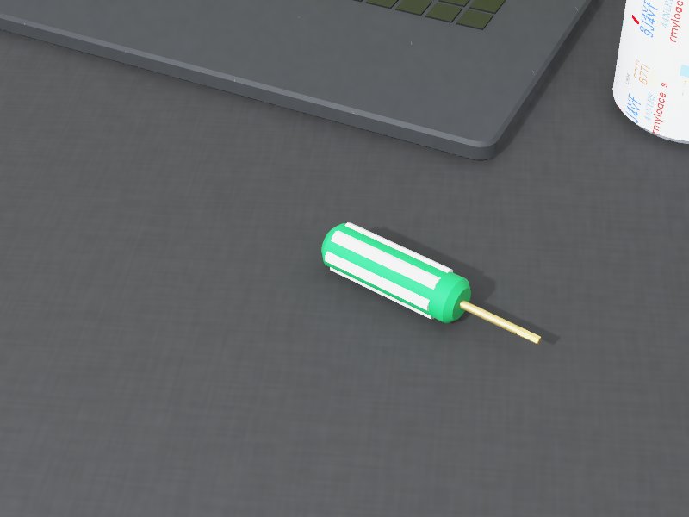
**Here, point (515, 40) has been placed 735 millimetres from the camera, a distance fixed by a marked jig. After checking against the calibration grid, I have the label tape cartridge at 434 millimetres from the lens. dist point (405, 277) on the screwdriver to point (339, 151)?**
Approx. 139 millimetres.

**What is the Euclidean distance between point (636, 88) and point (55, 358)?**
Approx. 361 millimetres.

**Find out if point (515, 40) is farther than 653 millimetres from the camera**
Yes.

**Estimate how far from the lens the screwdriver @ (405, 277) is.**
Approx. 565 millimetres.

